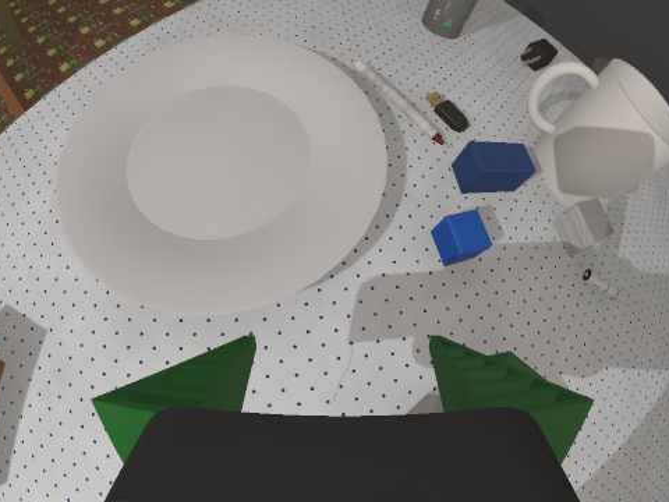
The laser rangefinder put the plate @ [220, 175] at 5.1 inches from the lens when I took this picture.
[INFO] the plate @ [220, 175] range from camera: 5.1 inches.
